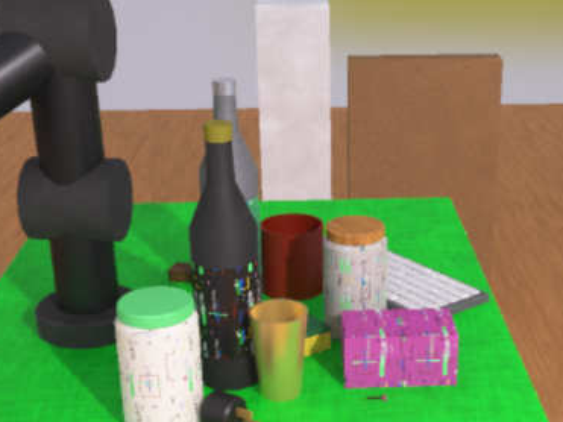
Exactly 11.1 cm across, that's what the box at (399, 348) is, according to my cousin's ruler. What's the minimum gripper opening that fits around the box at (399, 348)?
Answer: 11.1 cm
